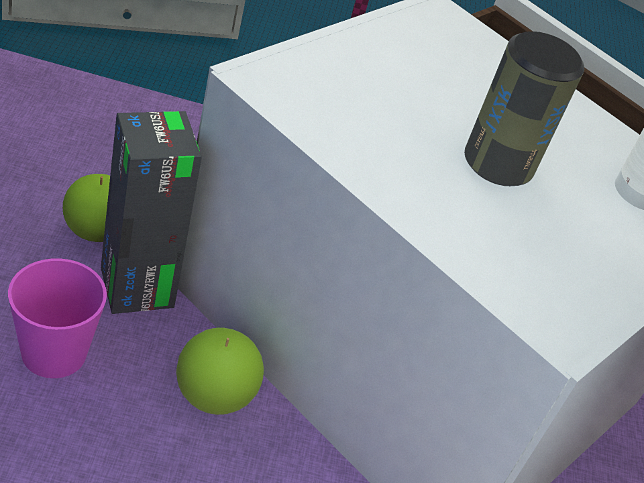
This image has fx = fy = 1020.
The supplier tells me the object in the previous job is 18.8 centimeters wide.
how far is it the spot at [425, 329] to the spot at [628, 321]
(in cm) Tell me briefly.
Roughly 16.2 centimeters.
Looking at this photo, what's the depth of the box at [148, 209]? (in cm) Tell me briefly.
96.1 centimeters or so.
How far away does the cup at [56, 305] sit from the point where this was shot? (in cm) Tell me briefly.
Looks like 100.2 centimeters.
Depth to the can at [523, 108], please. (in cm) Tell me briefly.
82.5 centimeters from the camera.
